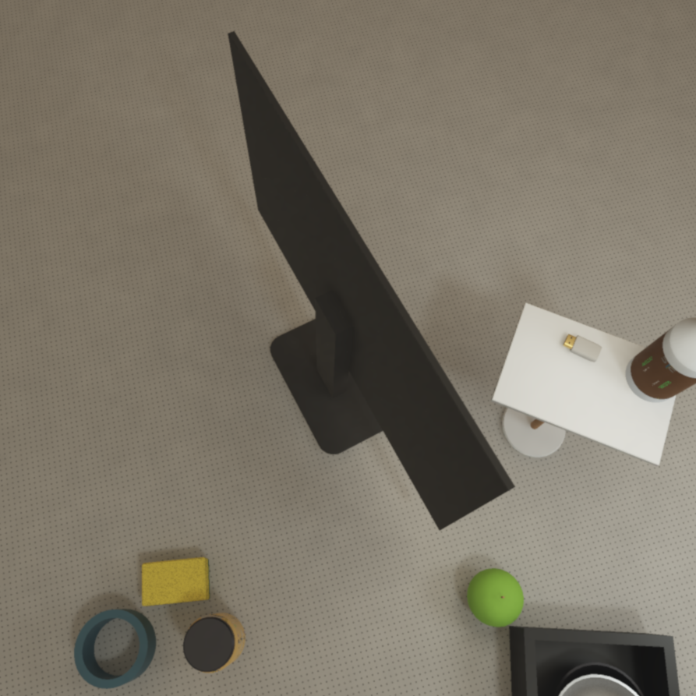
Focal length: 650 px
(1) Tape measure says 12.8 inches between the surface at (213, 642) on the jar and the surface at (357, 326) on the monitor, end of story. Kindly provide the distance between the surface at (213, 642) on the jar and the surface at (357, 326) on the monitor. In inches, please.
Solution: 12.8
